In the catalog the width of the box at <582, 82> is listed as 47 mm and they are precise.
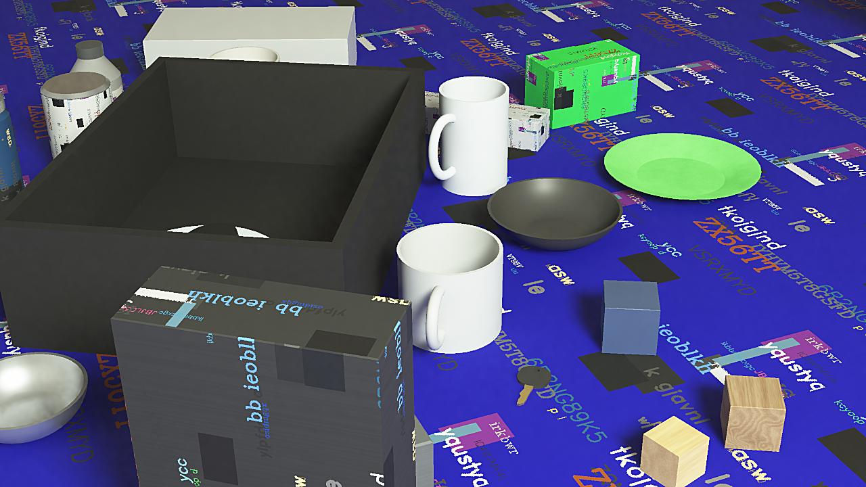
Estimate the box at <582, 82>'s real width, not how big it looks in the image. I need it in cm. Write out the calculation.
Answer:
True size ≈ 4.7 cm (given)
There's nothing to calculate: the width is 4.7 cm.
